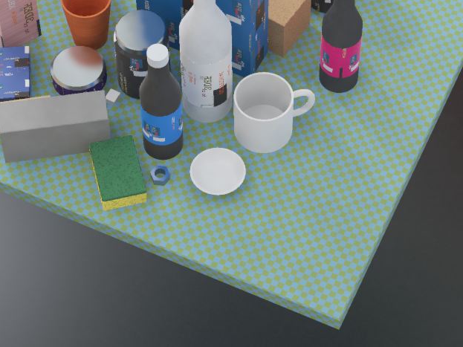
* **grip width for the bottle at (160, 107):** 6 cm
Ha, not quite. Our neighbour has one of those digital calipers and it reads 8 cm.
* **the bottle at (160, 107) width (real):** 8 cm
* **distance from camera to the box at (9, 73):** 363 cm
